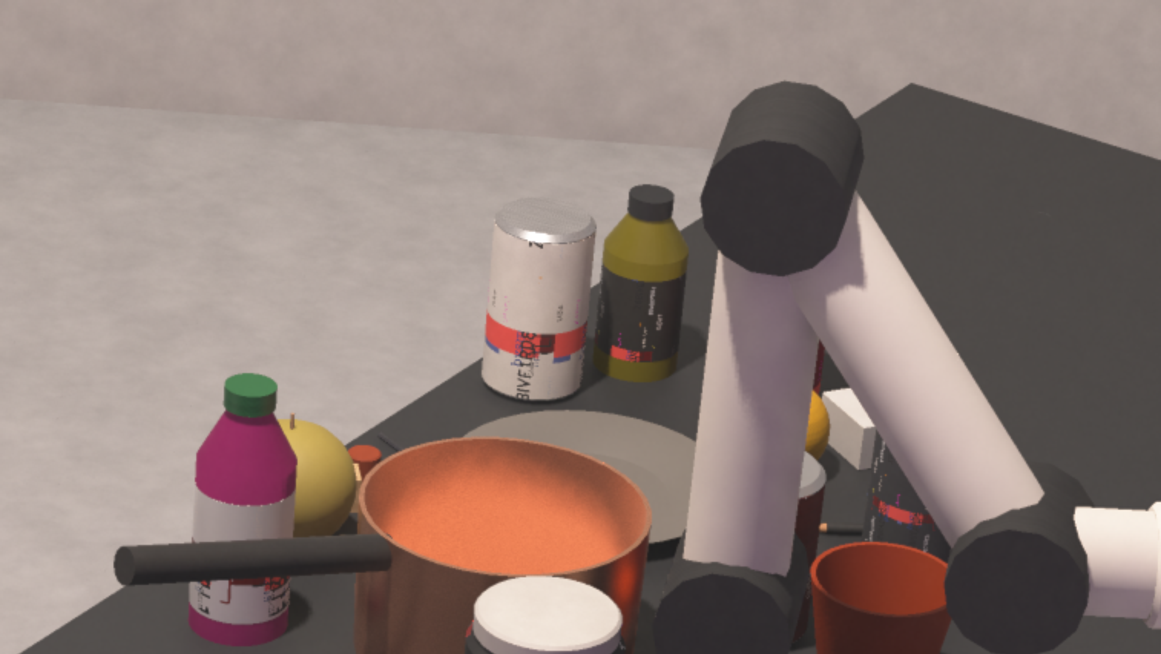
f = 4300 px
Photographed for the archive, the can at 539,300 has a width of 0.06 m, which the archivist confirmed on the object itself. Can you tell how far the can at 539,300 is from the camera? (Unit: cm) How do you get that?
Actual size ~ 6.0 cm (your figure)
Opposite edges: (488, 296), (587, 304)
Size in the image = sqrt((587 - 488)**2 + (304 - 296)**2) = 99 px
Distance = focal length * actual size / size in the image = 4300 * 6.0 / 99 = 260.6 cm
